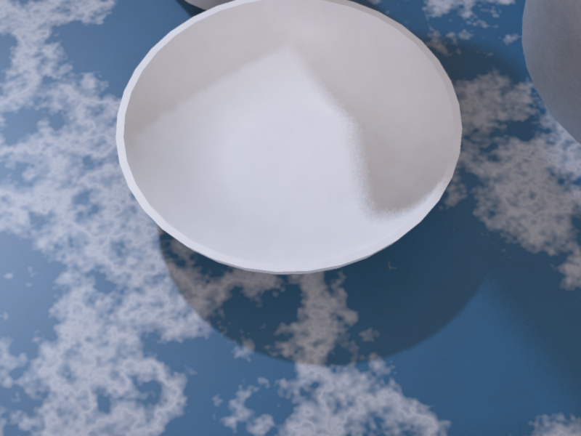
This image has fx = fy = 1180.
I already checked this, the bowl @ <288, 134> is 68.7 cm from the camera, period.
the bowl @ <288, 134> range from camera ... 68.7 cm.
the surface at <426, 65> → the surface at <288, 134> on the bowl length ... 8.9 cm.
